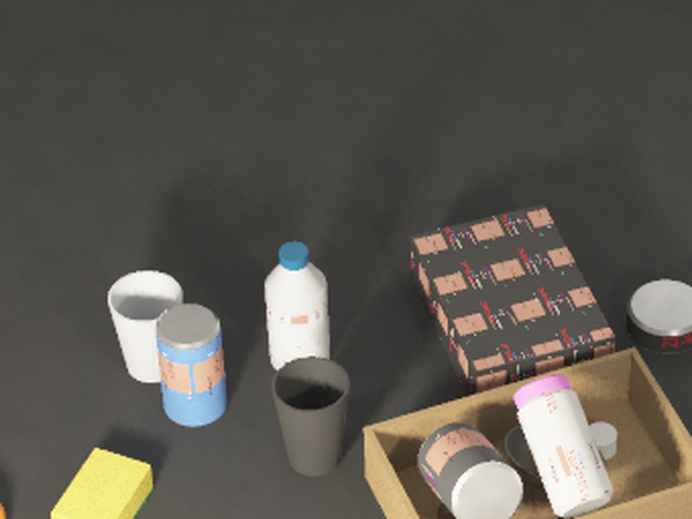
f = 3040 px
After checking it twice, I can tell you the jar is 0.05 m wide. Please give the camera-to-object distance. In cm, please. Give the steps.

True size = 5.0 cm, as given
Edge pixels: (533, 457), (592, 434)
Size in the image = sqrt((592 - 533)^2 + (457 - 434)^2) = 63 px
Depth = focal length * true size / size in the image = 3040 * 5.0 / 63 = 241.3 cm
